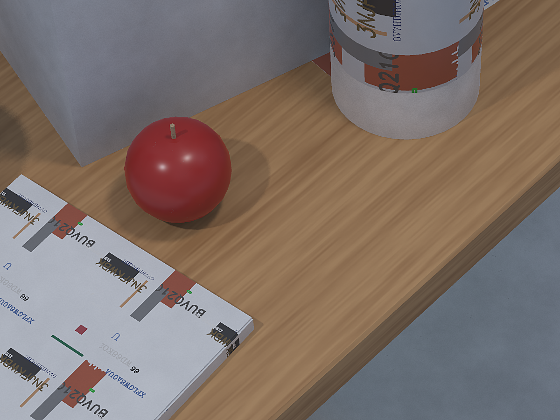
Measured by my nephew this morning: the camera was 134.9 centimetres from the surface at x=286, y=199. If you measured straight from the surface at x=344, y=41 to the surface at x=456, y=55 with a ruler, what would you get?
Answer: Straight line: 7.6 centimetres.
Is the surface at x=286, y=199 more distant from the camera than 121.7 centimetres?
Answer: yes
